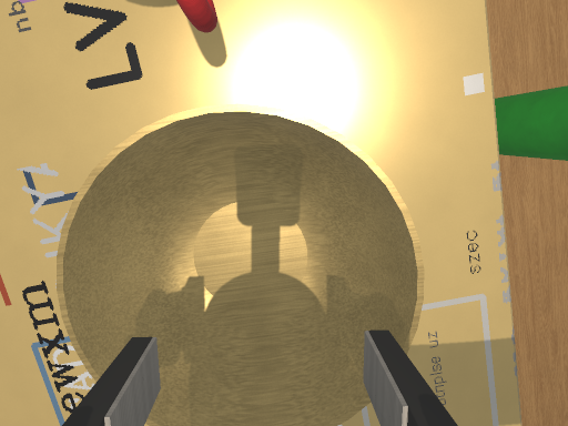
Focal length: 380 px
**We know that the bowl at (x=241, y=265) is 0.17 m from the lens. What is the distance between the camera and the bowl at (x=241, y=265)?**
0.17 m.

